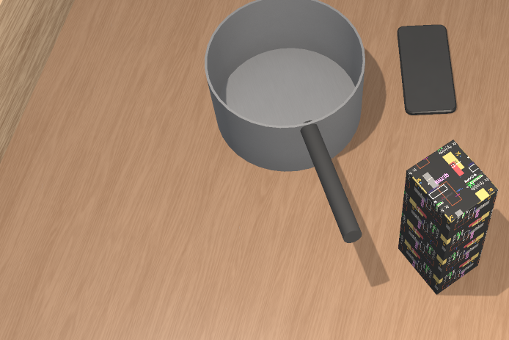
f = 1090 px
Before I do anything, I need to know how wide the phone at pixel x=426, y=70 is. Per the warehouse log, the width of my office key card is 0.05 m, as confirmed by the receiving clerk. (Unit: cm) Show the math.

Distance from the camera: about 147.6 cm
Endpoints: (401, 72), (451, 67)
Size in the image = sqrt((451 - 401)^2 + (72 - 67)^2) = 50 px
True size = distance from the camera * size in the image / focal length = 147.6 * 50 / 1090 = 6.8 cm
